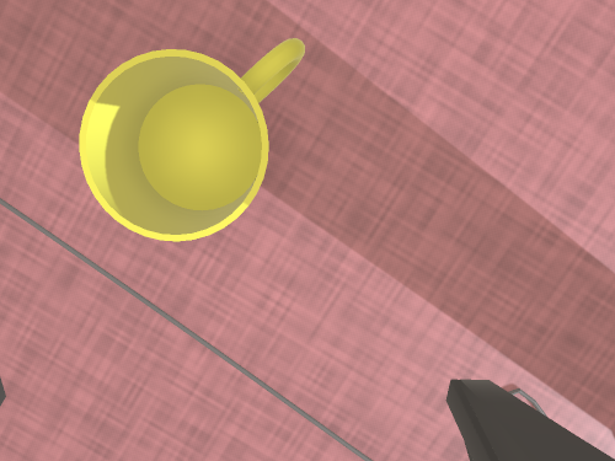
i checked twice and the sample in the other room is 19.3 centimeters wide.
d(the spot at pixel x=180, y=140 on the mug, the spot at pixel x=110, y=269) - 9.6 centimeters
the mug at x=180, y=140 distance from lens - 28.8 centimeters
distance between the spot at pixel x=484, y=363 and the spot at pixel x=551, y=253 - 8.1 centimeters
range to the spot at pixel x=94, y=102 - 19.8 centimeters
